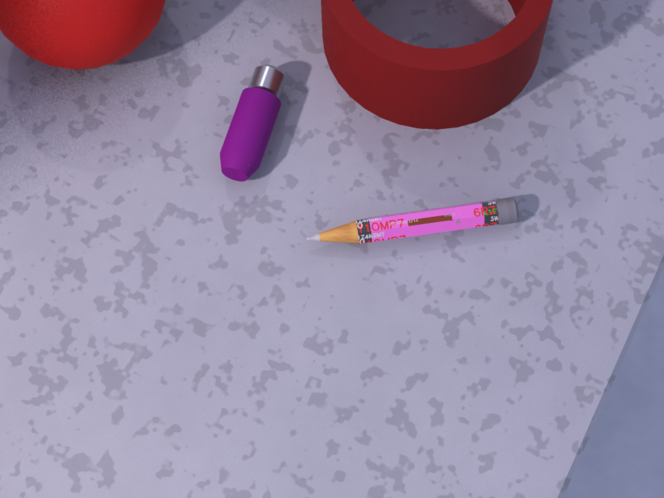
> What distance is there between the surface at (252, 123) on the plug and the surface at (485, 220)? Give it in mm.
103 mm.
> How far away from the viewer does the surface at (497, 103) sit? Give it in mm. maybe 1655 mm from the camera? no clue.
552 mm.
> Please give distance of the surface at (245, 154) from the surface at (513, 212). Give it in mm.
111 mm.
